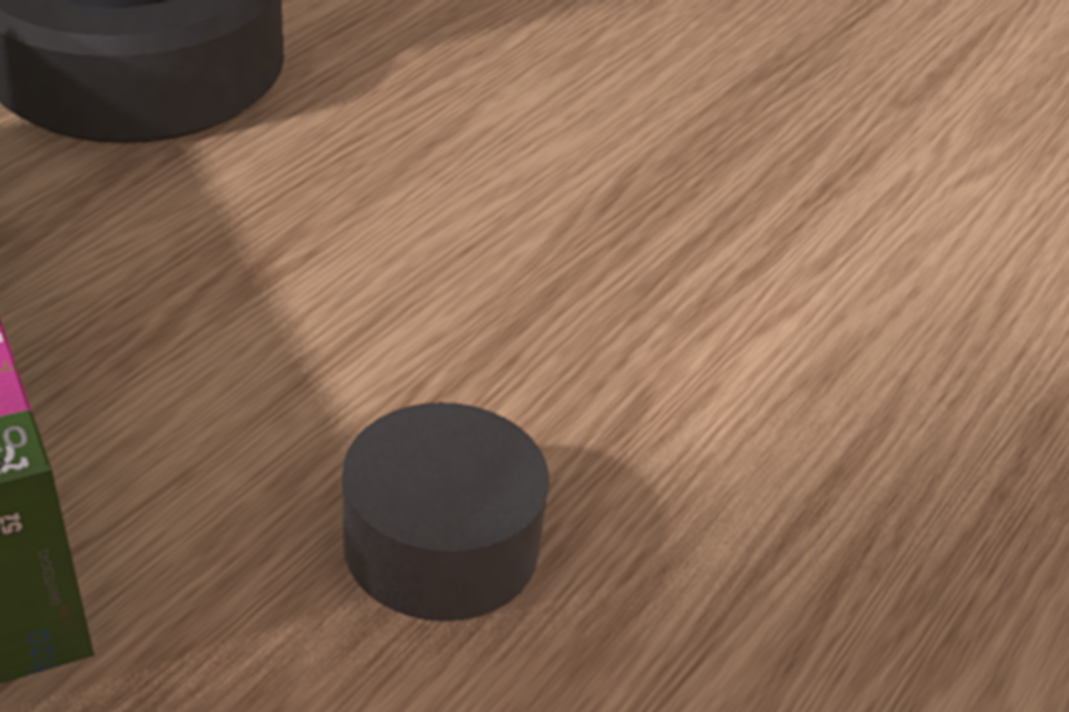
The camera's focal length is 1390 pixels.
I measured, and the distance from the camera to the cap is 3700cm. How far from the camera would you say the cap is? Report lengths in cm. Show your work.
3700cm can't be right, so I'll go by the picture.
Physical size ≈ 4.2 cm
Opposite edges: (342, 512), (545, 512)
Apparent size = 545 - 342 = 203 px
Depth = focal length * physical size / apparent size = 1390 * 4.2 / 203 = 28.8 cm
